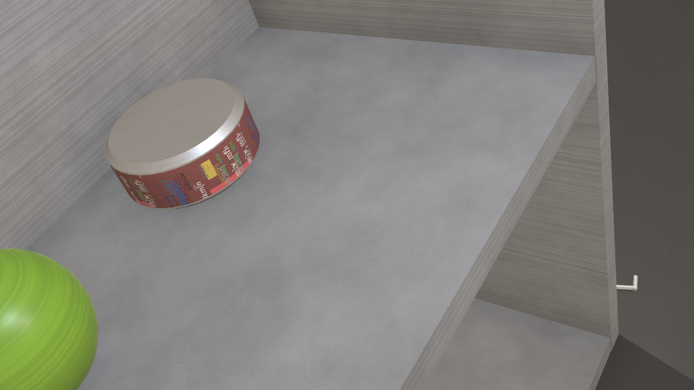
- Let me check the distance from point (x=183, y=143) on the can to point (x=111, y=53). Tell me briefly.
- About 96 mm, straight-line.
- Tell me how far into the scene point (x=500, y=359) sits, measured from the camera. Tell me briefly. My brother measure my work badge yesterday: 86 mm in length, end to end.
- About 600 mm from the camera.
